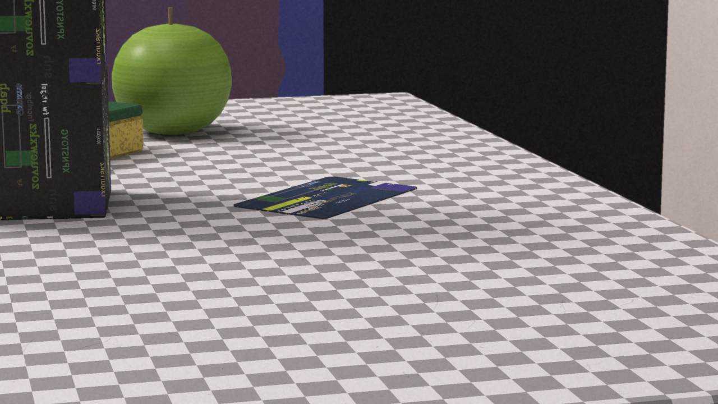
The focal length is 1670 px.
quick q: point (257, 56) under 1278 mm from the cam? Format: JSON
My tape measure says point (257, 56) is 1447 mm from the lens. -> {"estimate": false}
